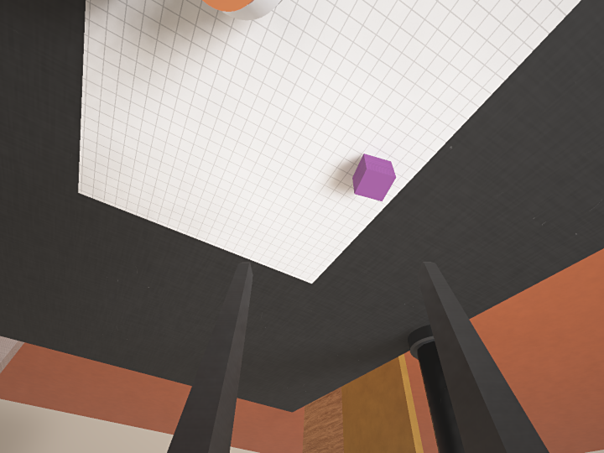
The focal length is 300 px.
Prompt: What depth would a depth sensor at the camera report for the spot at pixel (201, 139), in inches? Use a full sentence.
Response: In camera coordinates, the spot at pixel (201, 139) has a depth of 11 inches.

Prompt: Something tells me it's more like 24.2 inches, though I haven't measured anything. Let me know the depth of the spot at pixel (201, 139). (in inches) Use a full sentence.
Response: The depth of the spot at pixel (201, 139) is 11 inches.

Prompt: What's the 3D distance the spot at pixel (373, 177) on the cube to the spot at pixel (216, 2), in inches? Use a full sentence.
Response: As the crow flies, the spot at pixel (373, 177) on the cube to the spot at pixel (216, 2) is 7.1 inches.

